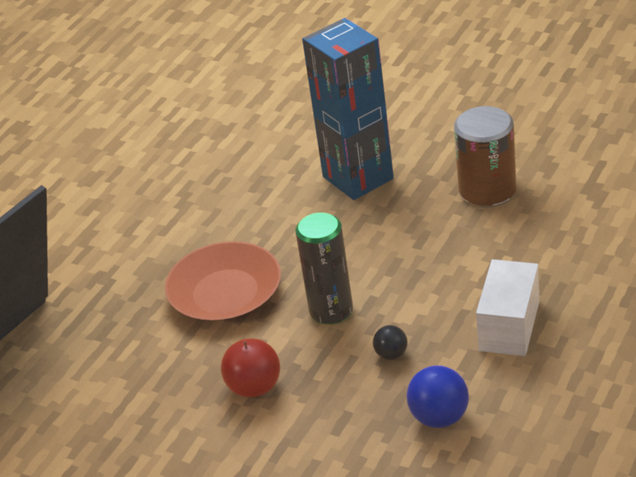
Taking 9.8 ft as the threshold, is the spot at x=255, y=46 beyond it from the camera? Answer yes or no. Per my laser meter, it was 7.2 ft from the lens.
no
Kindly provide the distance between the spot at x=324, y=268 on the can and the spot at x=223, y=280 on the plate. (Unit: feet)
0.6 ft
